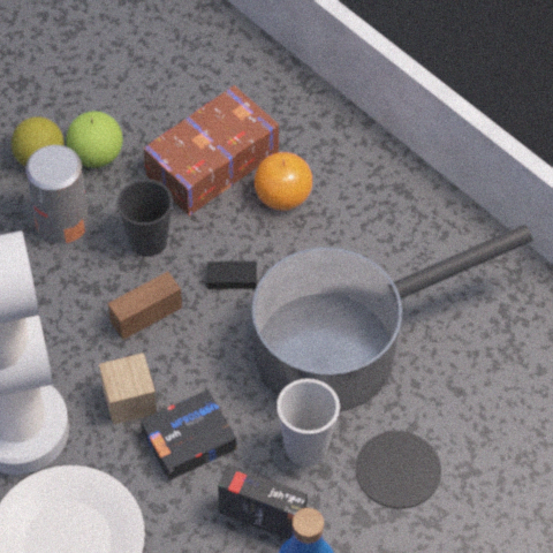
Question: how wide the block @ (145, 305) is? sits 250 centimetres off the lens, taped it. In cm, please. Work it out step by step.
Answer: Distance = 250.0 cm (from the question)
Edge pixels: (136, 288), (154, 321)
Span in the image = √((154 - 136)² + (321 - 288)²) = 38 px
Focal length ≈ 1790 px
Real span = distance · span in the image / focal length = 250.0 · 38 / 1790 = 5.3 cm
